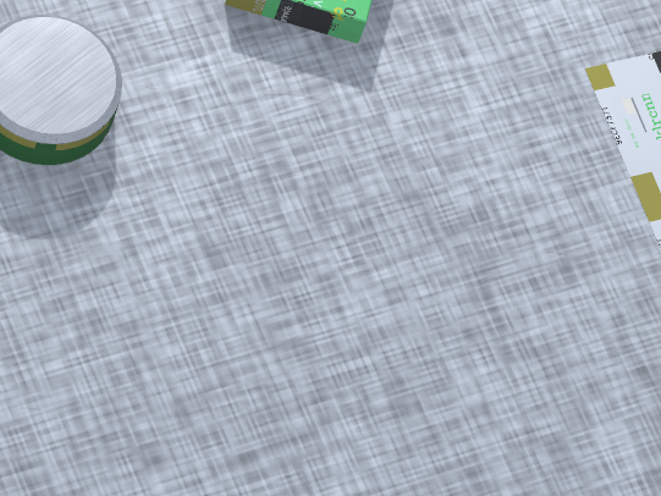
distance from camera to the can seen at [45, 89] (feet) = 8.7
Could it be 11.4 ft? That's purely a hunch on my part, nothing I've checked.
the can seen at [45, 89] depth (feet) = 8.7
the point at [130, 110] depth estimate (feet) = 8.8
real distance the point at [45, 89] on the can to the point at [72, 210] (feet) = 0.2
